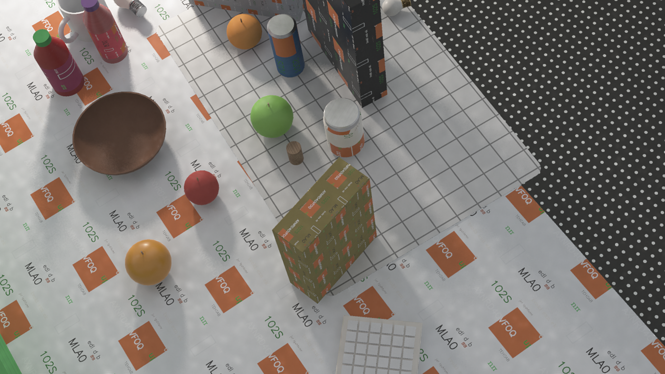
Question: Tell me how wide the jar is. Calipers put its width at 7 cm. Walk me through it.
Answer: Real span ≈ 7.0 cm, as given
Answer: 7.0 cm
